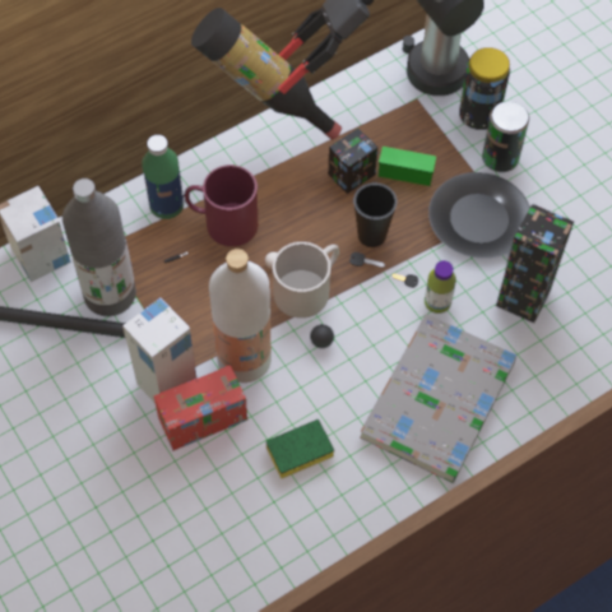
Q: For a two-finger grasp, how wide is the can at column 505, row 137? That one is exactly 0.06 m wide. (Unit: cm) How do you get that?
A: Actual size = 6.0 cm (given)
There's nothing to calculate: the width is 6.0 cm.
